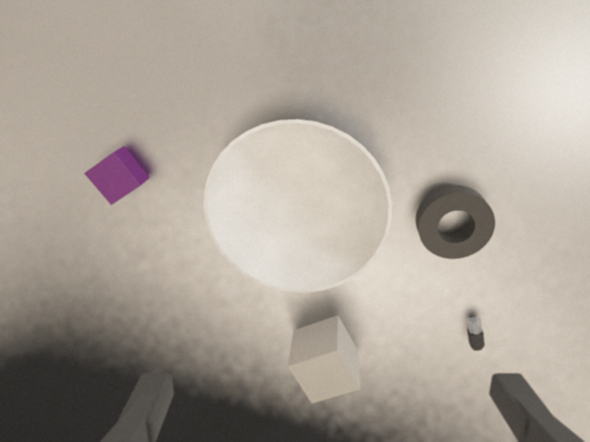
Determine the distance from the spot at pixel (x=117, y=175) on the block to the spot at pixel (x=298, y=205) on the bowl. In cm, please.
approximately 16.6 cm
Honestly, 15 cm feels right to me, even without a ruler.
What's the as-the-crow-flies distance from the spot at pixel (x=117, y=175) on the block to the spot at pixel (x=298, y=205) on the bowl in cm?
approximately 16.6 cm
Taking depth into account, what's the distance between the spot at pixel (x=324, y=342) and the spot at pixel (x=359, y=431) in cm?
approximately 17.7 cm
